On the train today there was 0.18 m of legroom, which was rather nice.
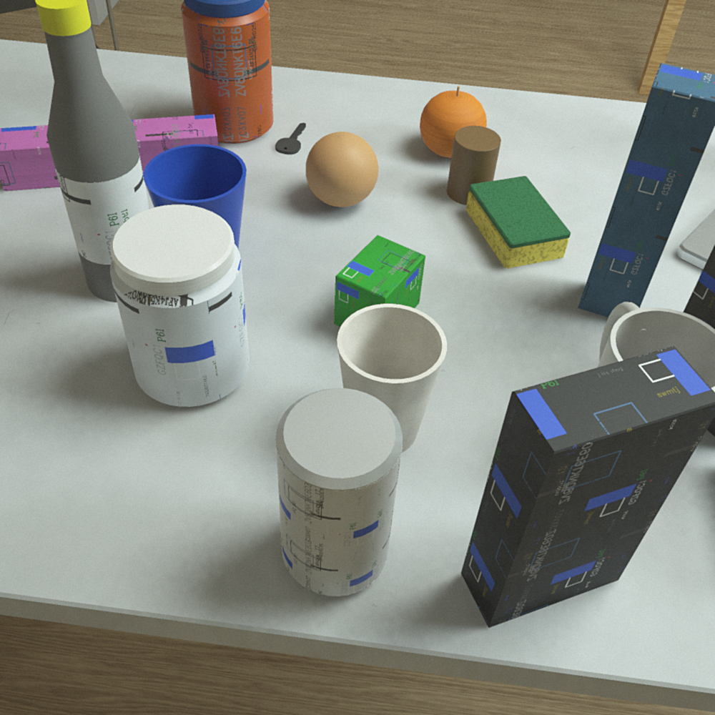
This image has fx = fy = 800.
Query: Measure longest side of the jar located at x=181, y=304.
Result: 0.139 m
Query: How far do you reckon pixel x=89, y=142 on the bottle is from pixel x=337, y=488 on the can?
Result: 0.309 m
